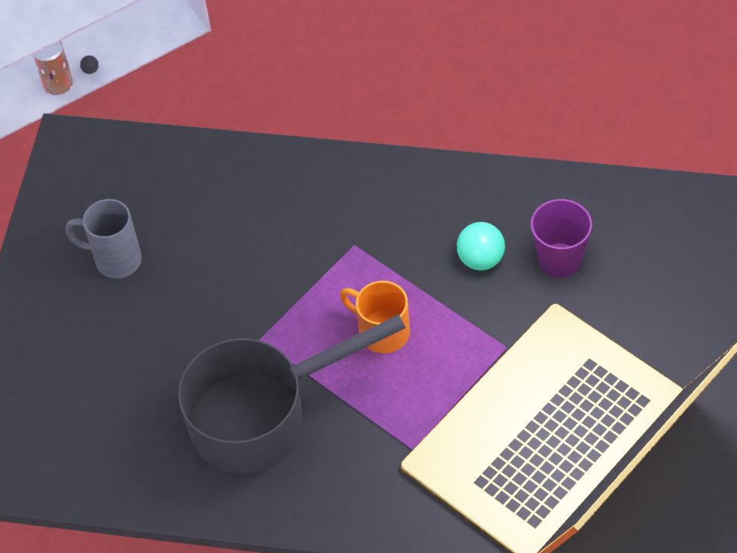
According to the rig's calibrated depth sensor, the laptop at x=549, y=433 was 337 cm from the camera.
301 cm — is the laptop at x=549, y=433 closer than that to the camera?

No

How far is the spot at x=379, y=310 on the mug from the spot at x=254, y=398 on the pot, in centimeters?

~28 cm

